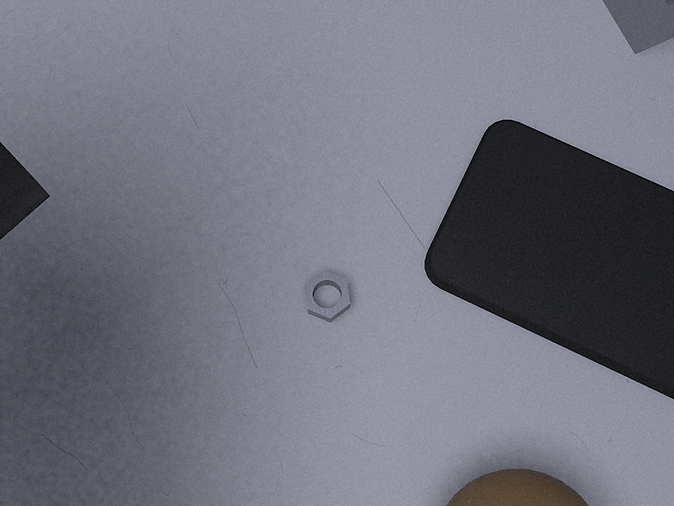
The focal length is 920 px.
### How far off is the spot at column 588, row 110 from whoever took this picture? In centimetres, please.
around 37 centimeters

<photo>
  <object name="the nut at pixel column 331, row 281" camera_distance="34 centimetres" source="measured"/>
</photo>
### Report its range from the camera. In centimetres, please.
34 centimeters

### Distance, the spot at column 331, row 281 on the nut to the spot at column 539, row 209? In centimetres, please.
around 8.3 centimeters

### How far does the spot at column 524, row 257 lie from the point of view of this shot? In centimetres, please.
around 34.1 centimeters

